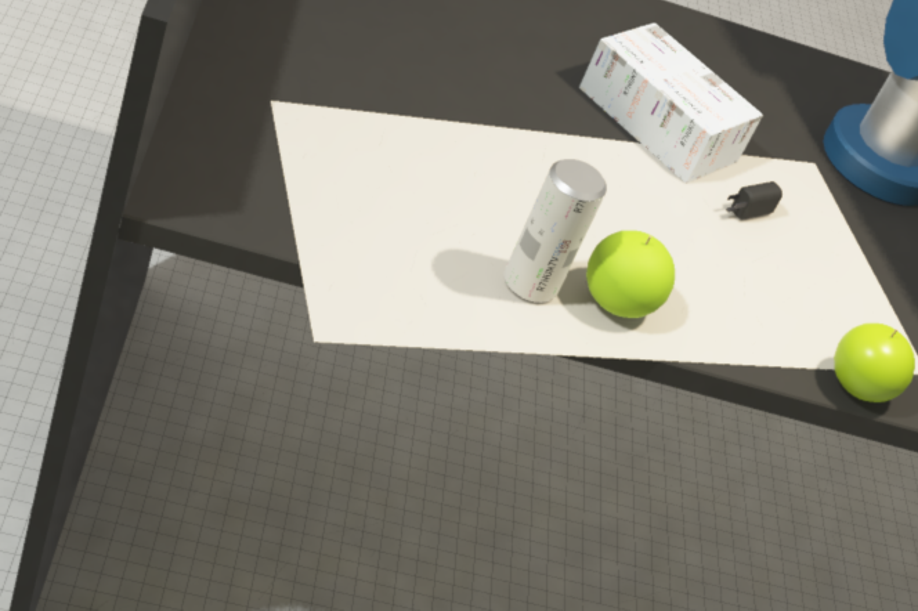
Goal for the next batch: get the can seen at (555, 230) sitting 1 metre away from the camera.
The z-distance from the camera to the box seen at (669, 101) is 1.63 metres.
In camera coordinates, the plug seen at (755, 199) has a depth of 1.61 metres.
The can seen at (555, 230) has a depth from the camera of 1.37 metres.
